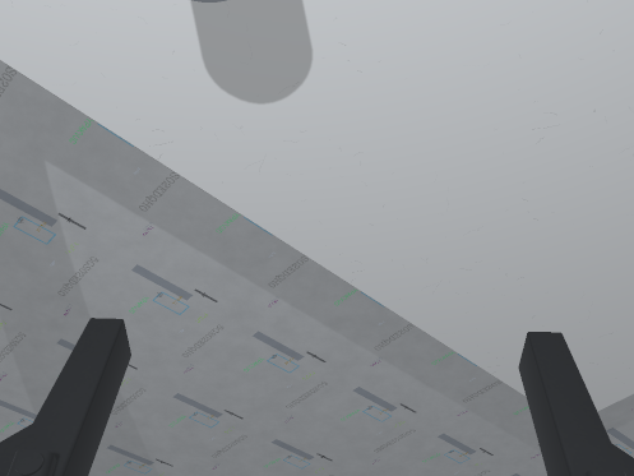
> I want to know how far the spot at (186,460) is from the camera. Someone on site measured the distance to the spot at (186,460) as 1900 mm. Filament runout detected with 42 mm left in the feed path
You said it's 1900 mm.
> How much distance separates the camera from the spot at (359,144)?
That's 486 mm.
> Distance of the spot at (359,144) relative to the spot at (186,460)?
It comes to 1619 mm.
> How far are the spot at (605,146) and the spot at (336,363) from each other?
I get 1189 mm.
